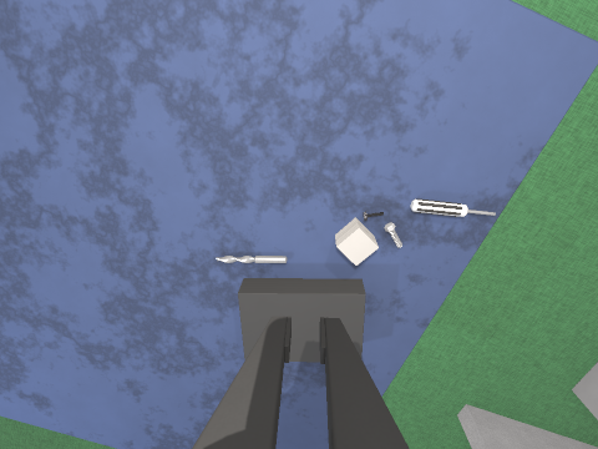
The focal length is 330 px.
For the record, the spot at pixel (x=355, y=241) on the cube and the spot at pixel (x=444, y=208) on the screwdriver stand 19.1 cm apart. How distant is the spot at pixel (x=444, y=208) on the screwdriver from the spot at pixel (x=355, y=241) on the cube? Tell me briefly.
No need to estimate: it's 19.1 cm.
